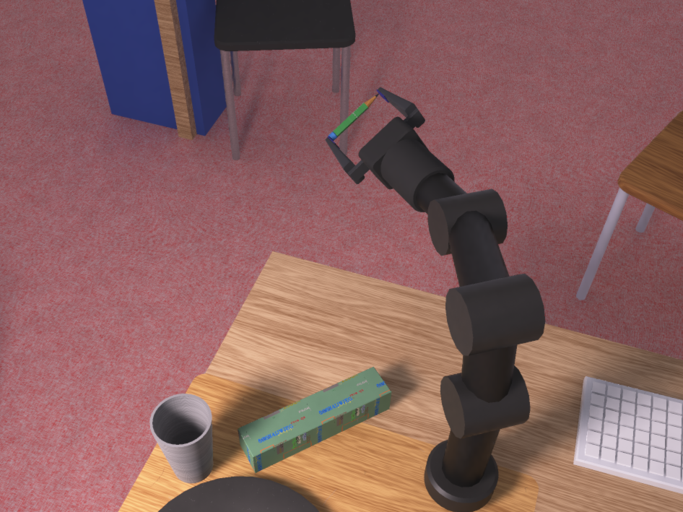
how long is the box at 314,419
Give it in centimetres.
Approximately 19.6 cm

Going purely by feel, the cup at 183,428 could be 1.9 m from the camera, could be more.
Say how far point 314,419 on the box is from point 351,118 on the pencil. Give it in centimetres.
Approximately 41.5 cm

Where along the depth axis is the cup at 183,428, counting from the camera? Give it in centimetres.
Approximately 91.1 cm

